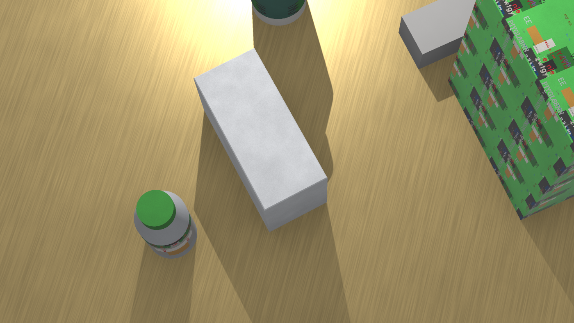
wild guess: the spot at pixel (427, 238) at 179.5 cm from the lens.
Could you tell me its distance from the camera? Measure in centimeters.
That's 87 cm.
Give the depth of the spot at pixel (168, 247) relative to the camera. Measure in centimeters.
About 82.7 cm from the camera.
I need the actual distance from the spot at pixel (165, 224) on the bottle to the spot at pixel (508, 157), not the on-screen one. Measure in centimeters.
About 29.1 cm, straight-line.
